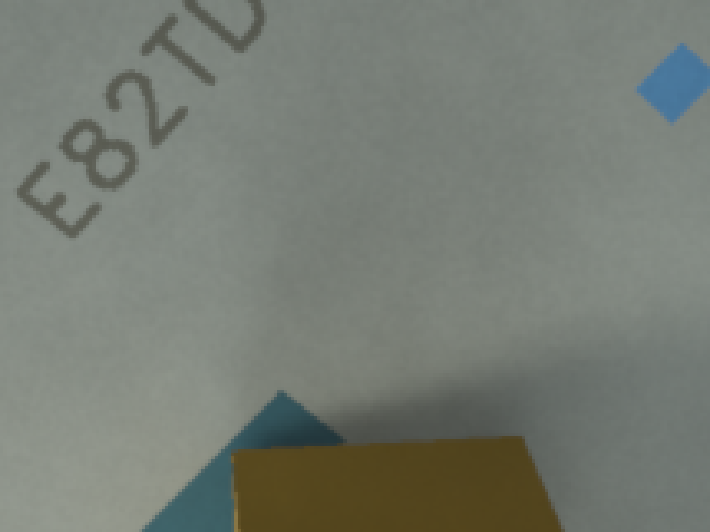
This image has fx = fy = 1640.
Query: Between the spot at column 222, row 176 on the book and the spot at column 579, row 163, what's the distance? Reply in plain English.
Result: Straight-line distance, the spot at column 222, row 176 on the book to the spot at column 579, row 163: 1.3 in.
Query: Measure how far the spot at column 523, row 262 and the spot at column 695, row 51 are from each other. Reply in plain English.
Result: Going straight from the spot at column 523, row 262 to the spot at column 695, row 51 covers 1 in.
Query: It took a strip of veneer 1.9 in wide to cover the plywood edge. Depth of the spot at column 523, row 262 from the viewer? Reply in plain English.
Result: Relative to the camera, the spot at column 523, row 262 sits at a depth of 6.3 in.
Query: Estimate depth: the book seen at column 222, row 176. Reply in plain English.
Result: The distance between the lens and the book seen at column 222, row 176 is 6 in.
